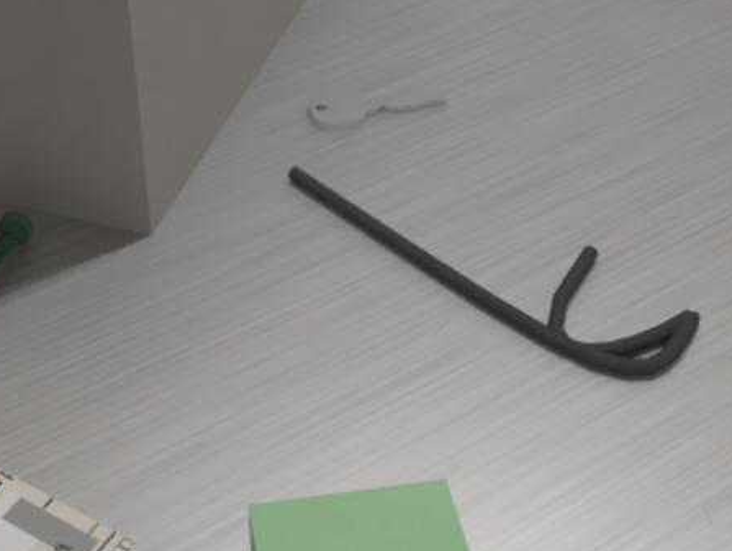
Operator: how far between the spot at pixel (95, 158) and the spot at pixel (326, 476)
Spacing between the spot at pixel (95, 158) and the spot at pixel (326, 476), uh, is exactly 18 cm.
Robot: 18 cm.
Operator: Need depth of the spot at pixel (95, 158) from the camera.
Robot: Roughly 59 cm.
